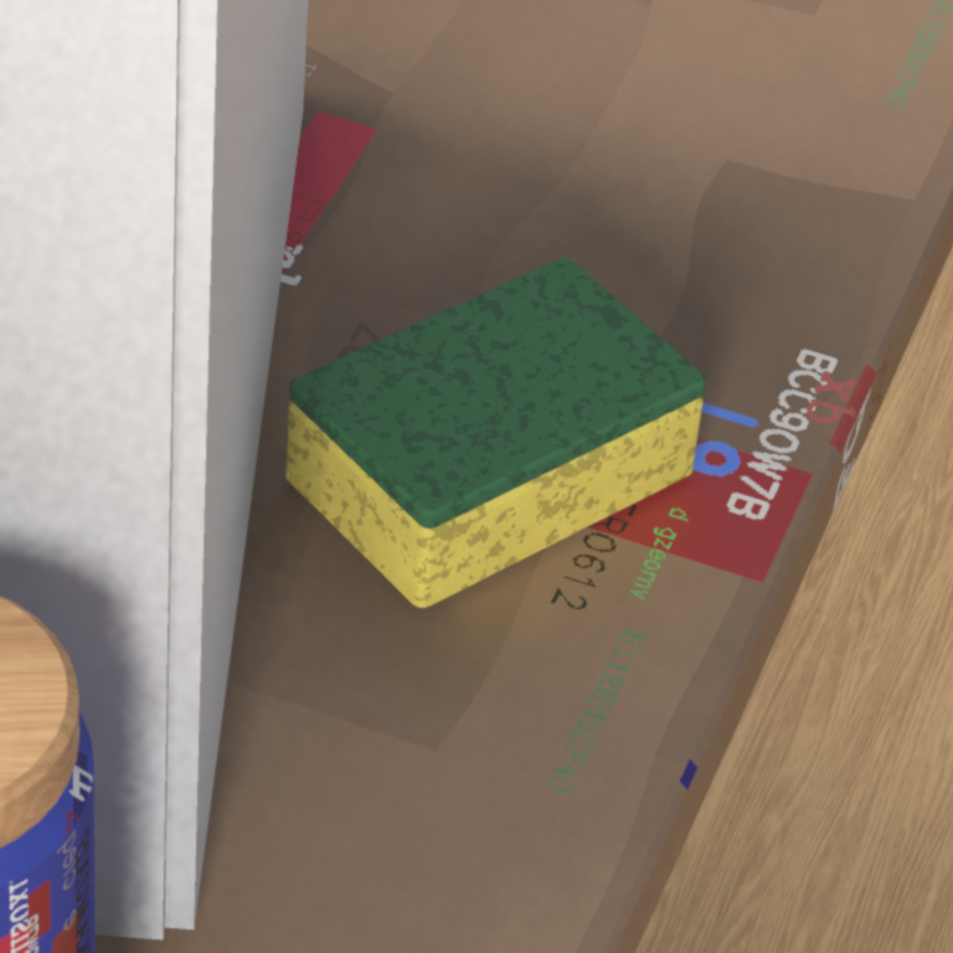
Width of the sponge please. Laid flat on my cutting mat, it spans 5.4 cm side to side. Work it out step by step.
Actual size ≈ 5.4 cm (from the question)
There's nothing to calculate: the width is 5.4 cm.
